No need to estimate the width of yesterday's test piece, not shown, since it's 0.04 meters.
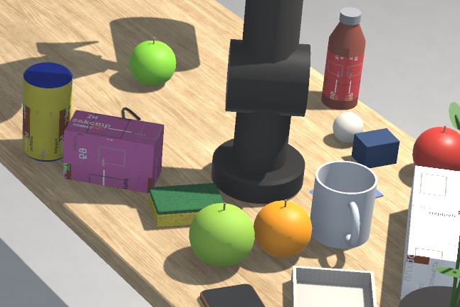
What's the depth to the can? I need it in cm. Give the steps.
Real span ≈ 6.5 cm
Edges: (22, 111), (71, 112)
Span in pixels = √((71 − 22)² + (112 − 111)²) = 49 px
Focal length ≈ 1740 px
Depth = focal length × real span / span in pixels = 1740 × 6.5 / 49 = 230.8 cm
